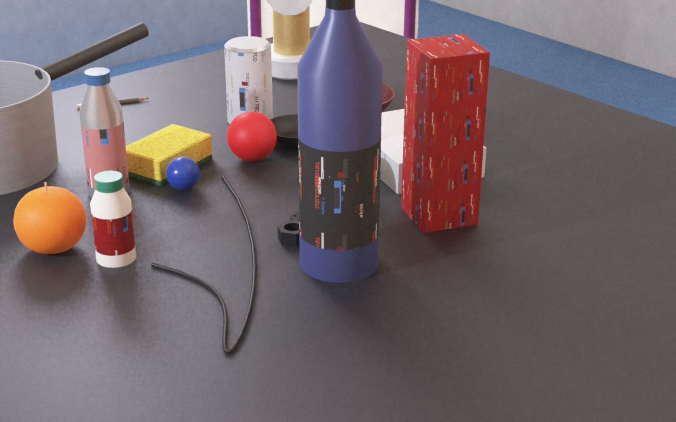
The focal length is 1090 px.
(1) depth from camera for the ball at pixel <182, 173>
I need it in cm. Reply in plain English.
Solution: About 136.7 cm.
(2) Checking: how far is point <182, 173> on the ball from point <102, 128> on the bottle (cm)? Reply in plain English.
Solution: Close to 11.4 cm.
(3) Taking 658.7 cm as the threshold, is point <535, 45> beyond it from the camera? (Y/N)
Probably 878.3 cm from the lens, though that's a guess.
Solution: N
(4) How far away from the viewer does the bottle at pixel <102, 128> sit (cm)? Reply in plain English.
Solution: Maybe 132.2 cm.
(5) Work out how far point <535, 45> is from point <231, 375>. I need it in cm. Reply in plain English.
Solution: Roughly 392.4 cm.
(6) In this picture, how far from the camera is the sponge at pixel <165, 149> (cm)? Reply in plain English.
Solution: Estimated at 141.9 cm.
